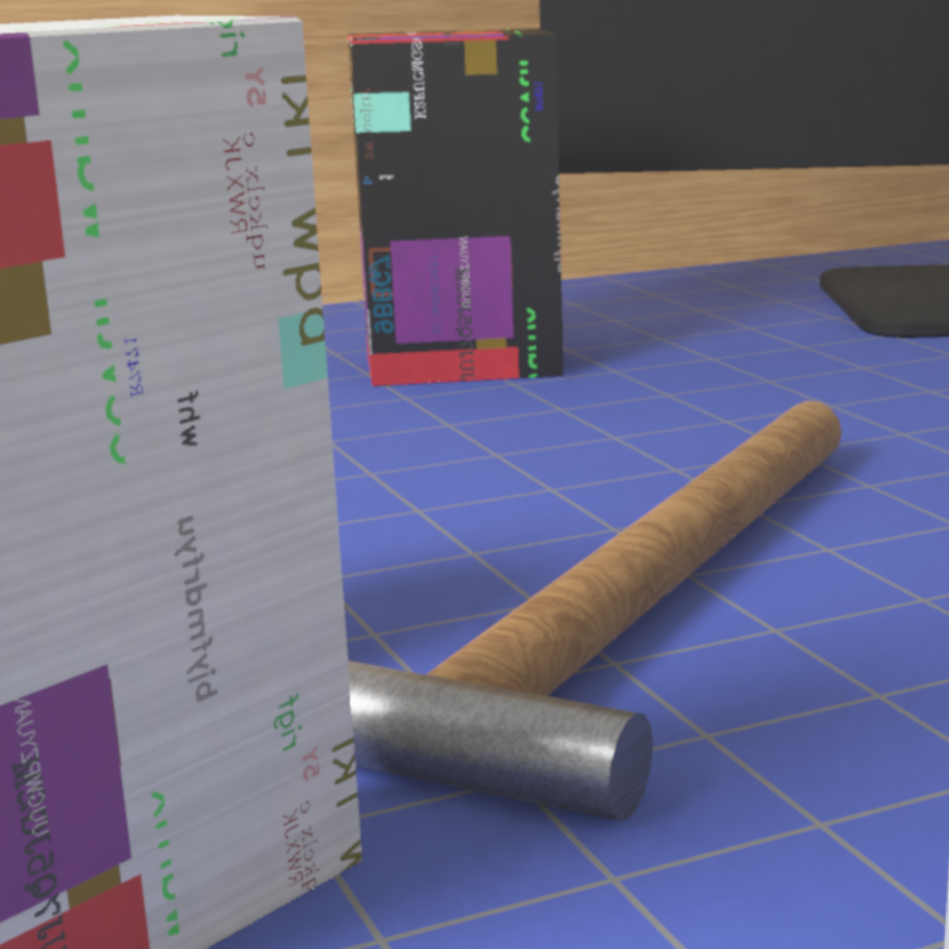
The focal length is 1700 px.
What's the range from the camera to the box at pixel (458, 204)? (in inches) 32 in
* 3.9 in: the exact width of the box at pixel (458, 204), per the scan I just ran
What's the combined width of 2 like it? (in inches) 7.8 in
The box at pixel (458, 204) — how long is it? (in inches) 6.7 in
